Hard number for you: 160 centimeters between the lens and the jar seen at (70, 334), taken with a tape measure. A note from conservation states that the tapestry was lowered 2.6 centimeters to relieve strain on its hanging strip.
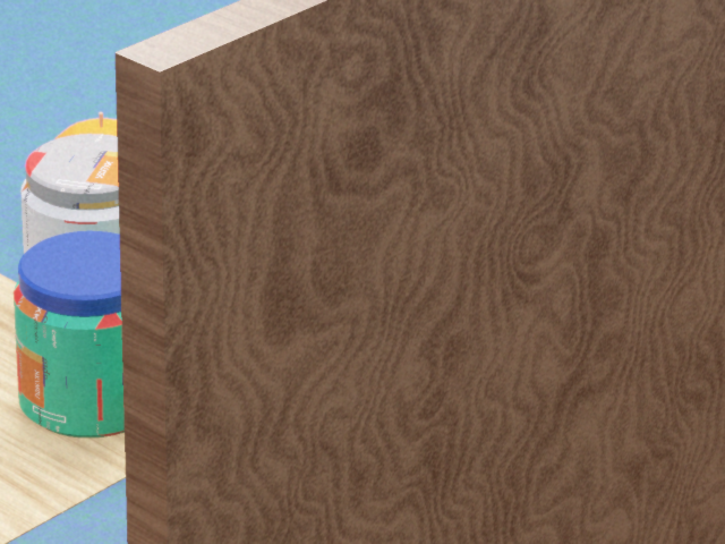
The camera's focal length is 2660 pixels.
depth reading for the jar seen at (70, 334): 160 centimeters
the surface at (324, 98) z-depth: 90.5 centimeters
